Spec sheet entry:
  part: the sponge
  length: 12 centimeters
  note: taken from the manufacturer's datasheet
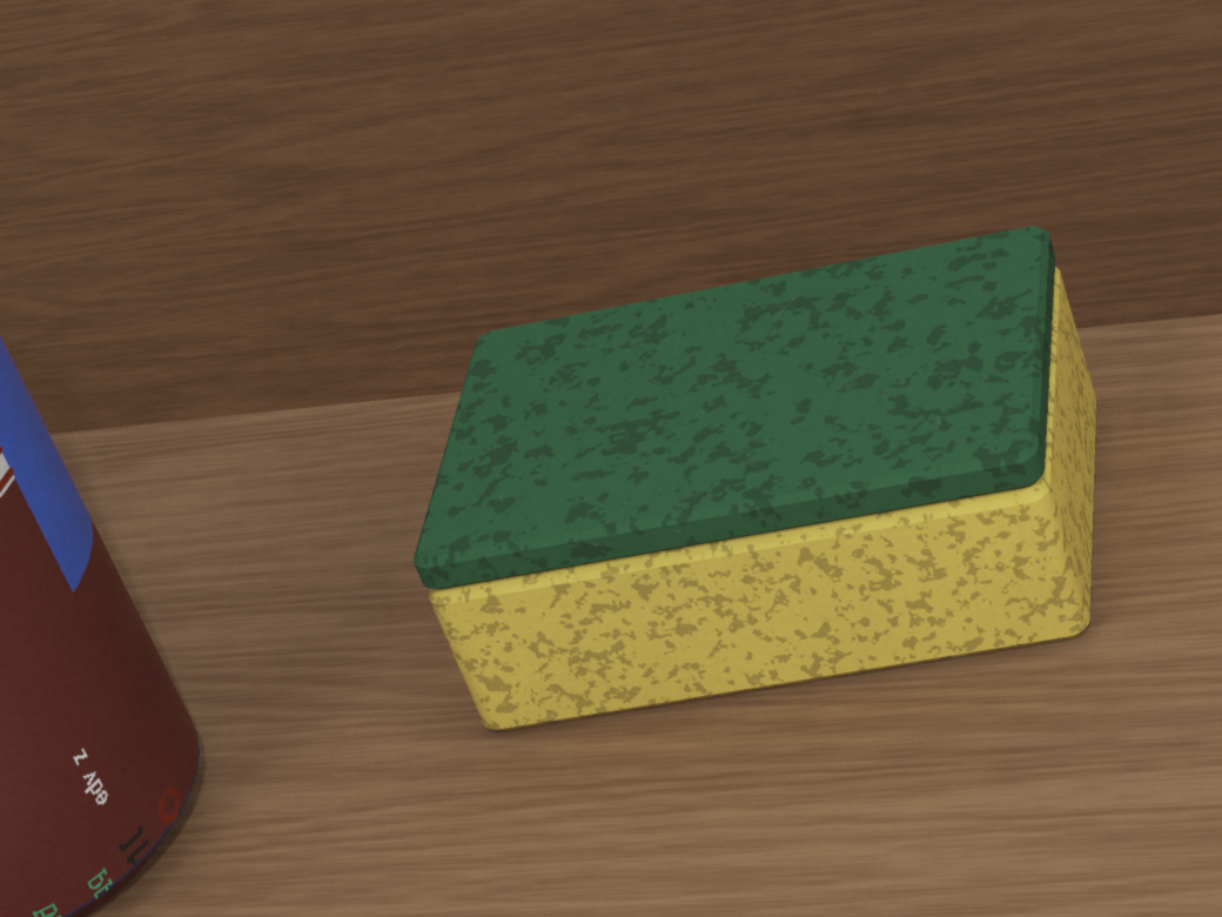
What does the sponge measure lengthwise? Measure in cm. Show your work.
Actual size ≈ 12.0 cm (as stated)
No estimate is needed, so the answer is 12.0 cm.
